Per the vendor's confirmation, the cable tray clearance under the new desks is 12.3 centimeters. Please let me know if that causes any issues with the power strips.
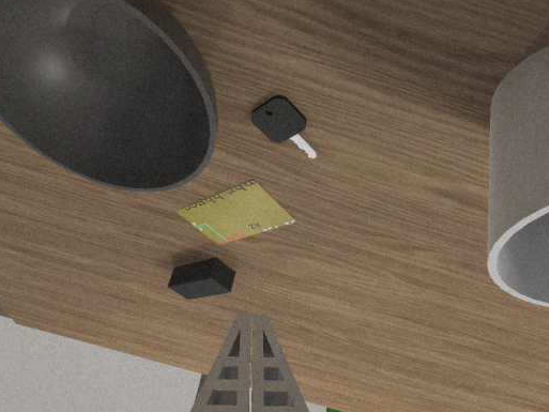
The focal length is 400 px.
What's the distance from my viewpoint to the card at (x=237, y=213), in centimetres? 31.8 centimeters
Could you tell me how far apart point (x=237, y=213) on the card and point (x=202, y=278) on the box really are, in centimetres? 9 centimeters
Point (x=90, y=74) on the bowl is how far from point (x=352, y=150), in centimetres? 16.1 centimeters
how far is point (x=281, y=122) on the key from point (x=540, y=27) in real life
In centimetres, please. 12.6 centimeters
